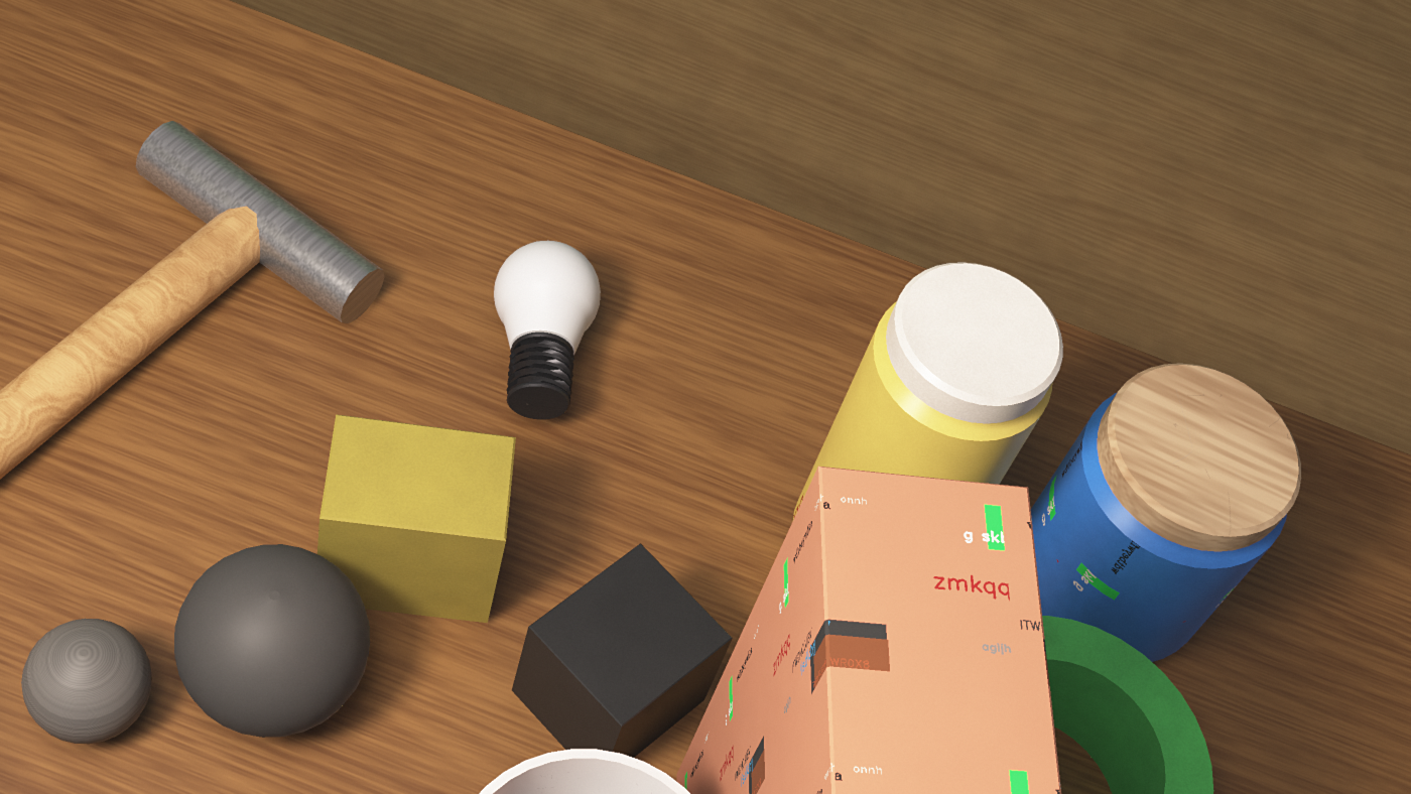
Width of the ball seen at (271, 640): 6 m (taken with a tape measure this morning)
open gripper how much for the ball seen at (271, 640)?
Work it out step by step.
6 m can't be right, so I'll go by the picture.
Distance from the camera ≈ 67.7 cm
Edge pixels: (174, 640), (369, 640)
Apparent size = 369 − 174 = 195 px
Focal length ≈ 1990 px
Physical size = distance from the camera × apparent size / focal length = 67.7 × 195 / 1990 = 6.6 cm
